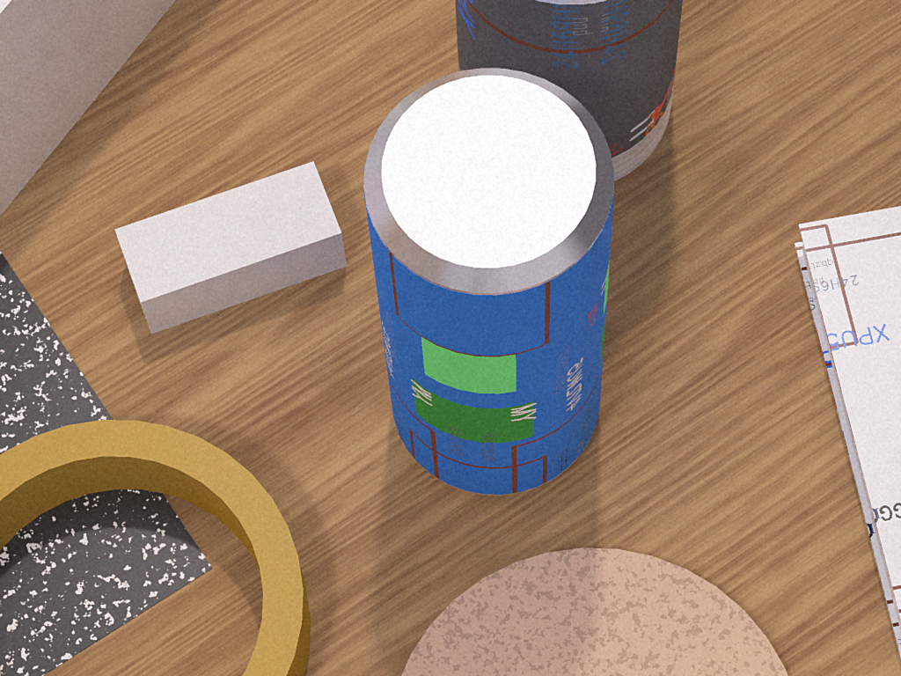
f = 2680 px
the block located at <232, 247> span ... 0.054 meters
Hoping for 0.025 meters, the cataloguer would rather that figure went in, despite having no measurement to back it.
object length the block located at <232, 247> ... 0.054 meters
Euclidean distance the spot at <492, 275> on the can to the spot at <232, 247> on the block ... 0.143 meters
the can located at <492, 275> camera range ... 0.555 meters
